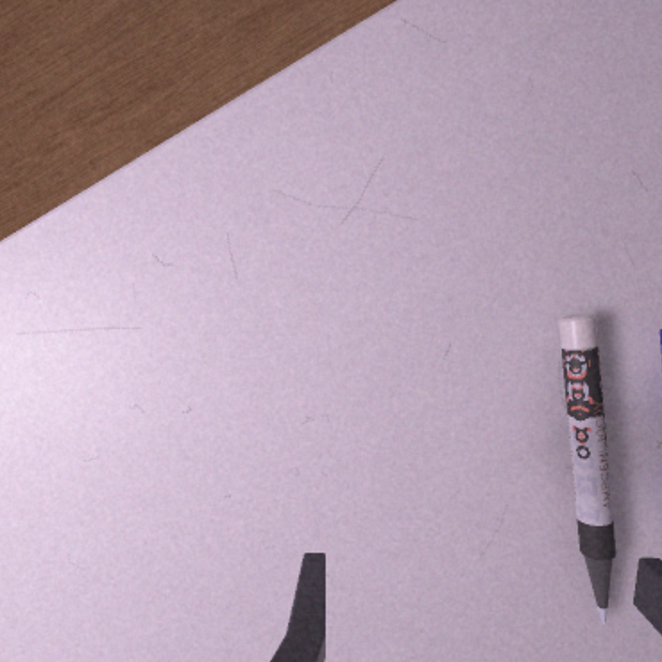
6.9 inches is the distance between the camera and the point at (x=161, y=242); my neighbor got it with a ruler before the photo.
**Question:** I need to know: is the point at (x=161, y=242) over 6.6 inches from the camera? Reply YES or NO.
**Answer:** YES

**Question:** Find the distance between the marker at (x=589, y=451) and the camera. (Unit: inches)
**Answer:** 6.6 inches

